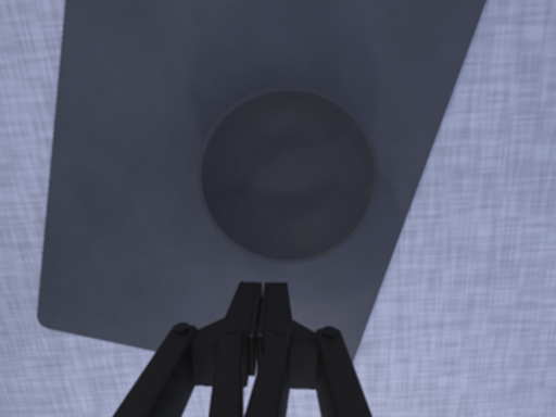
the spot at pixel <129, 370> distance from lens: 35 centimeters
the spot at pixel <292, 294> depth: 32.5 centimeters
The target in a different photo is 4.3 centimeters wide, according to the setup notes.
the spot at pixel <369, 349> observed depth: 34.4 centimeters
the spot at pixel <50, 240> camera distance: 31.1 centimeters
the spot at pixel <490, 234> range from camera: 31.3 centimeters
